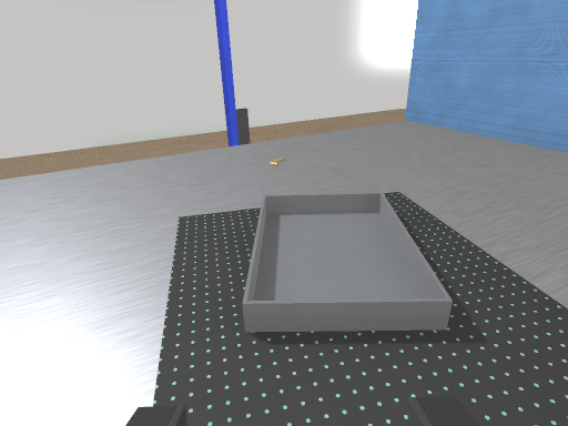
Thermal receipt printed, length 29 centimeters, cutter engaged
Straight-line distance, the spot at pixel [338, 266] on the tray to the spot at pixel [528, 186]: 36.6 centimeters.
